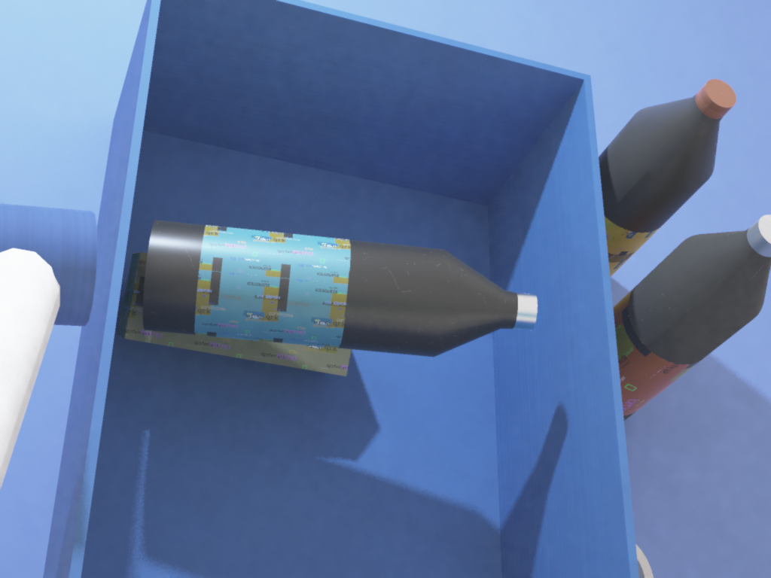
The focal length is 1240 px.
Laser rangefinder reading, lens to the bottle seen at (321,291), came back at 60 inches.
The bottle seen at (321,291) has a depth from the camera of 60 inches.
